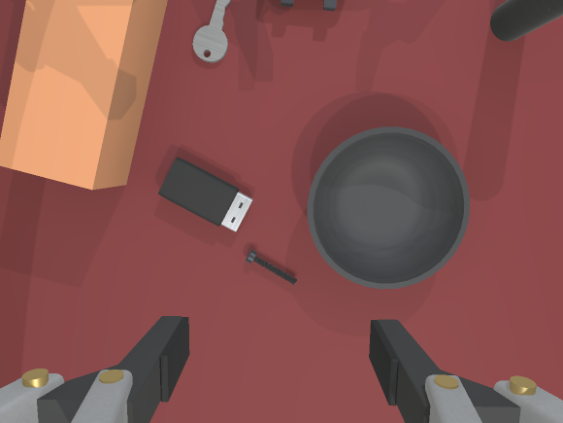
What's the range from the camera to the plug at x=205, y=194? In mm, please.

The distance between the lens and the plug at x=205, y=194 is 231 mm.

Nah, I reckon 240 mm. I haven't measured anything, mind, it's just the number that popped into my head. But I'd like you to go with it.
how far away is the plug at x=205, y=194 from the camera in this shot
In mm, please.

Relative to the camera, the plug at x=205, y=194 sits at a depth of 231 mm.

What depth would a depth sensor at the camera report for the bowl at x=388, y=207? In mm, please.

The scene depth at the bowl at x=388, y=207 is 242 mm.

